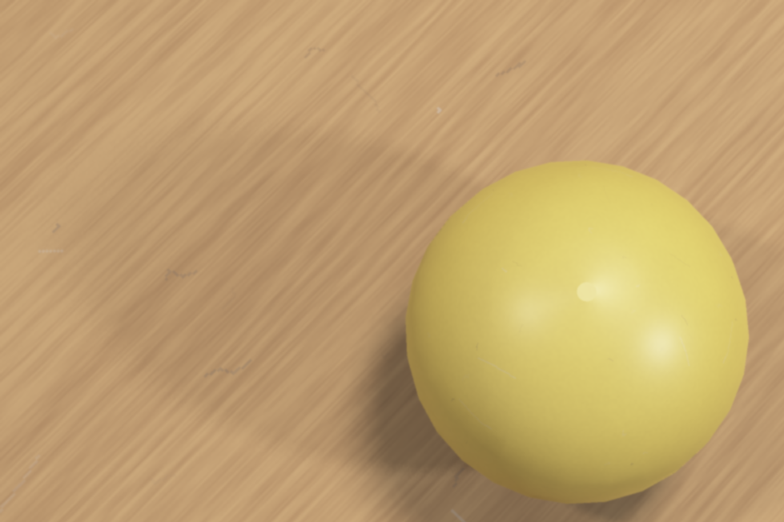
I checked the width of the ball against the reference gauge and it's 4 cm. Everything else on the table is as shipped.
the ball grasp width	4 cm
